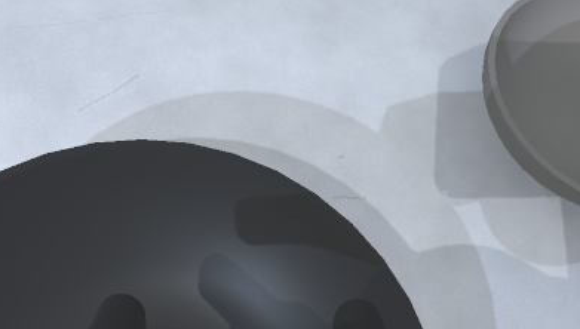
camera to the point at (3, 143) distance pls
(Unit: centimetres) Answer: 25 cm.
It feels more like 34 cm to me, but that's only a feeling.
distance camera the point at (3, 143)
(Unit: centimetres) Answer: 25 cm.
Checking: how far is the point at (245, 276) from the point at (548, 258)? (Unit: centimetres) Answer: 13 cm.
